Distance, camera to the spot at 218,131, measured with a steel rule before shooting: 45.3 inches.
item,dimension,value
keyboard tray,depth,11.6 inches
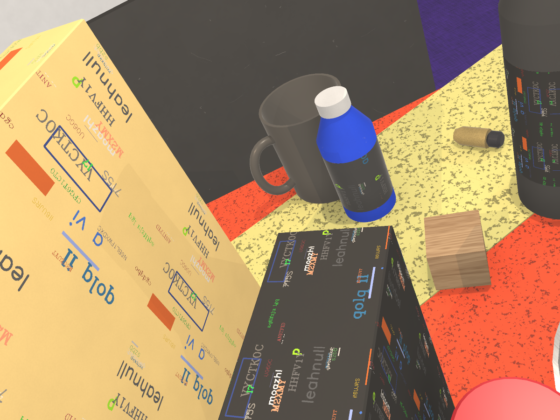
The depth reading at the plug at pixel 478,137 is 24.5 inches.
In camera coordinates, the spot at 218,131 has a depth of 45.3 inches.
